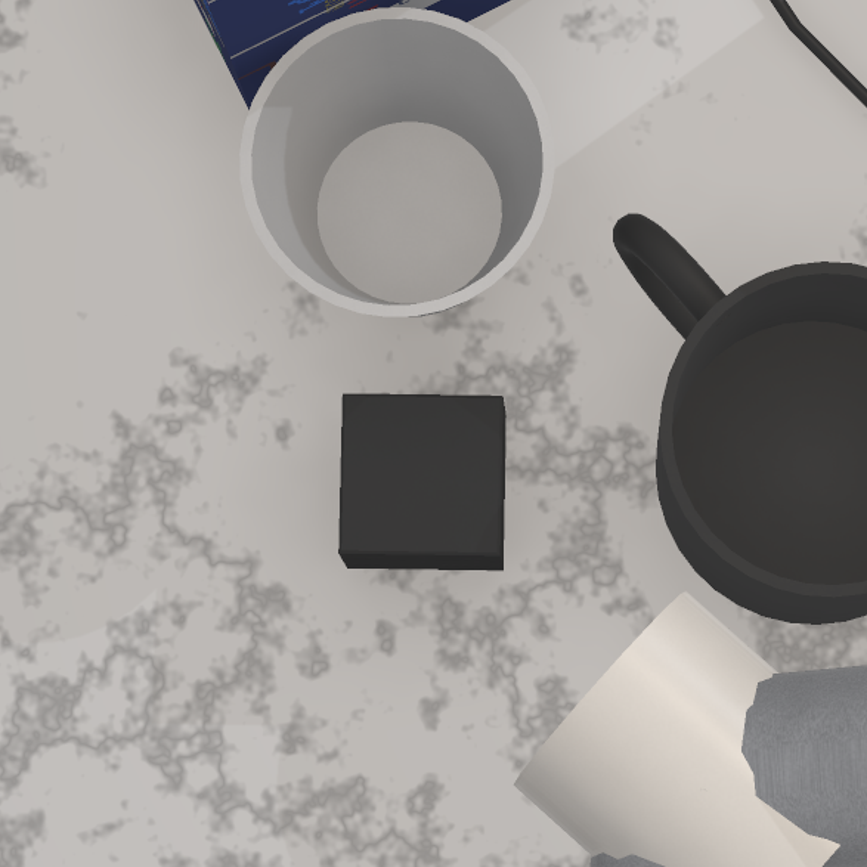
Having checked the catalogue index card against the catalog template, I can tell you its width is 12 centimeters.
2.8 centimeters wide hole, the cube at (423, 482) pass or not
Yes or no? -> no
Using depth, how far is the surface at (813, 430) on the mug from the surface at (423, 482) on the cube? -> 11.1 centimeters
